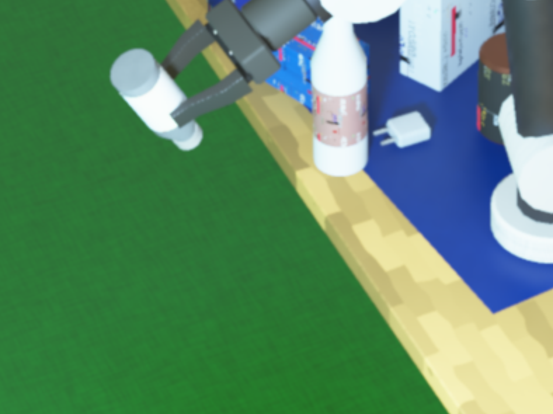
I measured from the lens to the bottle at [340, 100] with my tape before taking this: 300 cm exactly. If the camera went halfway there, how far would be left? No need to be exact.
That comes to 150 cm.
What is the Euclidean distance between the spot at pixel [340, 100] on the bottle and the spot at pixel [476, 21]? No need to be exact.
Straight line: 26 cm.
